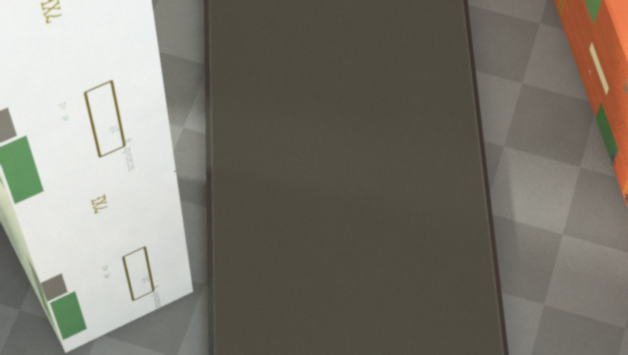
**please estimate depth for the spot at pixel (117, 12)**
27.4cm

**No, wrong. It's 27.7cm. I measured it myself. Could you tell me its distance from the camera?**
27.7cm

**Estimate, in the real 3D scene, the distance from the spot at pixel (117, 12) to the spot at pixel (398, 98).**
15.3cm

